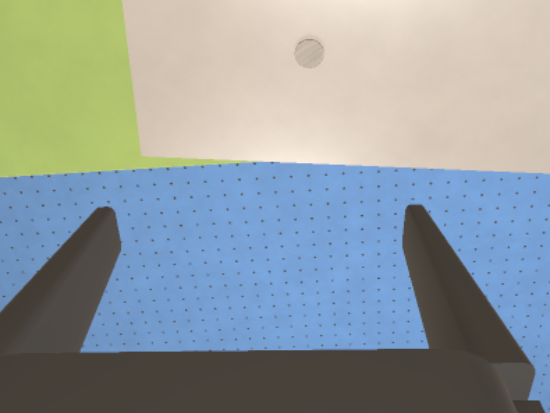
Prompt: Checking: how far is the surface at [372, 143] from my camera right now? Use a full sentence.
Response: Seen from the camera, the surface at [372, 143] lies at a depth of 40.9 centimetres.

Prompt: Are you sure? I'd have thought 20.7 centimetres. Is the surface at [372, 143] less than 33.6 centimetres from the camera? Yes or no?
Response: No

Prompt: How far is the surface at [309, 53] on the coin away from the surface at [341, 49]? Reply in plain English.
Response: Straight-line distance, the surface at [309, 53] on the coin to the surface at [341, 49]: 2.2 centimetres.

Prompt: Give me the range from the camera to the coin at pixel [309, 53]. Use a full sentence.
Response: Measured from the camera, the coin at pixel [309, 53] is 37.1 centimetres away.

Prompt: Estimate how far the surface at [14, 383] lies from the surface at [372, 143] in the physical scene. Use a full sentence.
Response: A string stretched from the surface at [372, 143] to the surface at [14, 383] would measure 35.2 centimetres.

